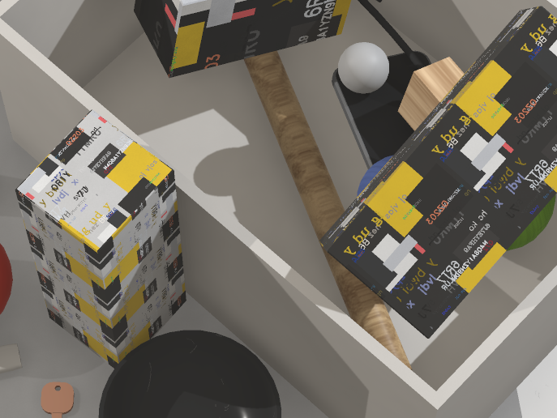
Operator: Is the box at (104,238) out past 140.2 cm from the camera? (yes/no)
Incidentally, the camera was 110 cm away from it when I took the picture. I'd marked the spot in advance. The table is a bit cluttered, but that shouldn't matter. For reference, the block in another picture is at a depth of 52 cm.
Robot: no
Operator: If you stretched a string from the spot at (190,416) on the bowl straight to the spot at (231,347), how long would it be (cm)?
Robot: I get 5.3 cm.
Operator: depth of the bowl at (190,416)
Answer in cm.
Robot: Depth: 126.2 cm.
